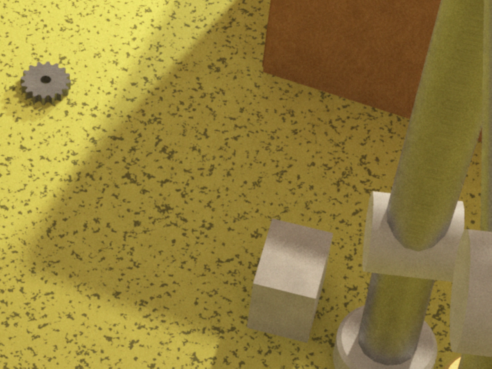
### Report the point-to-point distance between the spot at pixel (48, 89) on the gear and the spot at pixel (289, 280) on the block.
36 cm

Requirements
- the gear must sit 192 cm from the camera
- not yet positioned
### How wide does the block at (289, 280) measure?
6 cm

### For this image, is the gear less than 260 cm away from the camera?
Yes

